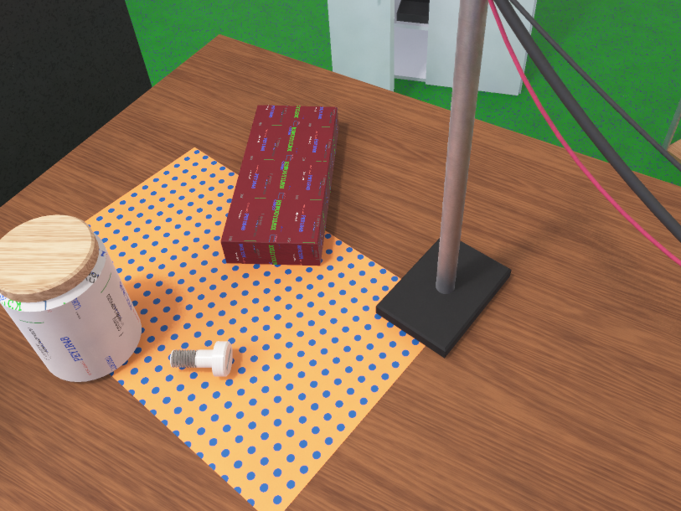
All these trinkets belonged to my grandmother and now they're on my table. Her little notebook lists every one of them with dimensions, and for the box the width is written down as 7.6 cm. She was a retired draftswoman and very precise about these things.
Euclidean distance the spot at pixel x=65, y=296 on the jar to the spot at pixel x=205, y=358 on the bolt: 9.9 cm.
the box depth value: 54.4 cm.
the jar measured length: 11.4 cm.
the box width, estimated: 7.6 cm.
